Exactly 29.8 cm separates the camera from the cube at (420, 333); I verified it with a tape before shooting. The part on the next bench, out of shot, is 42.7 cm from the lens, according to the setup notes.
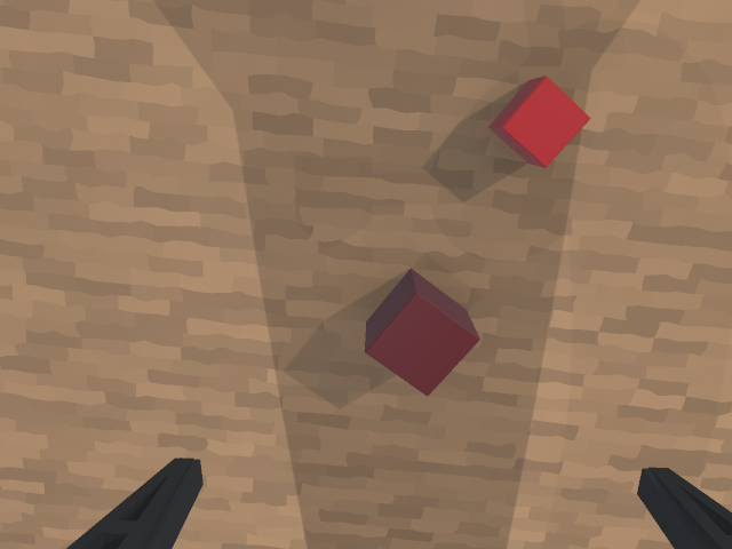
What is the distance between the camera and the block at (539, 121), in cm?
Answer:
It's 27.5 cm away.
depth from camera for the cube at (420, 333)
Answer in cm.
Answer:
It's 29.8 cm away.
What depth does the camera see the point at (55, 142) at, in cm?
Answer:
It's 31.9 cm away.
